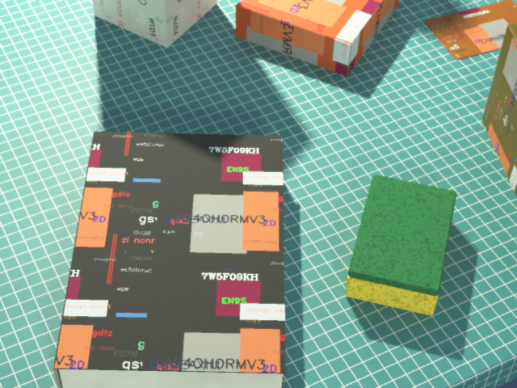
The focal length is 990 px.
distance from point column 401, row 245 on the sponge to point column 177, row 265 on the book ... 14.3 cm
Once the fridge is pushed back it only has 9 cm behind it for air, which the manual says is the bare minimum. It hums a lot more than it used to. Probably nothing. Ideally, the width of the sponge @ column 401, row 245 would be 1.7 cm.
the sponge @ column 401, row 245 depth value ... 62.6 cm
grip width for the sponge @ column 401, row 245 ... 5.6 cm
